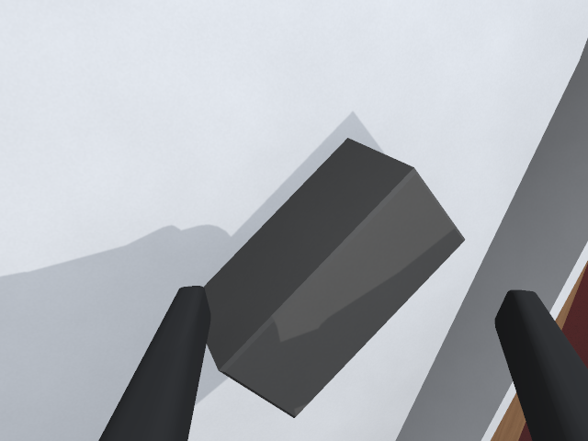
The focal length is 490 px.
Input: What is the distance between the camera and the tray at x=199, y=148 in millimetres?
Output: 131 mm.
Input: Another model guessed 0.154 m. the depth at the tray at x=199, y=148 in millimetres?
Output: That's 131 mm.
